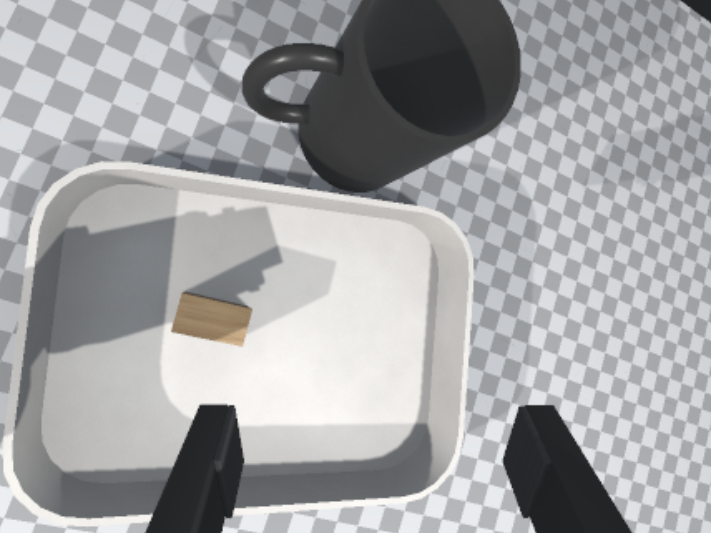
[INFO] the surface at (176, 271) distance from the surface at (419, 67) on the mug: 16.9 centimeters
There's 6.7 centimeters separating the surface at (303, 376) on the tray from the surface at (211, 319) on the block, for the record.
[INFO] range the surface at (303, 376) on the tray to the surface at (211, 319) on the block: 6.7 centimeters
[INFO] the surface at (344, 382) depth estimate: 24.8 centimeters
